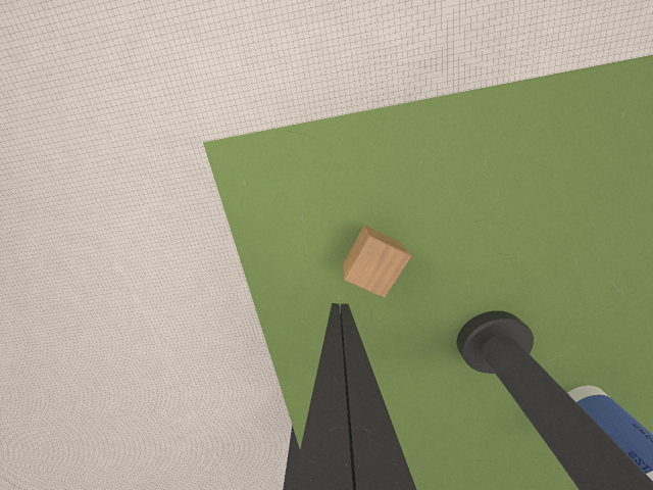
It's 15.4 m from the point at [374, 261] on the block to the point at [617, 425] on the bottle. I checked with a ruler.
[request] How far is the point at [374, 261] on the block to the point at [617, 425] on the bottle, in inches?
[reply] It looks closer to 15.4 inches, so I'd double-check that 15.4 m.
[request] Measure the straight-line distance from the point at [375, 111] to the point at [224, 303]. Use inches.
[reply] The distance is about 55.2 inches.
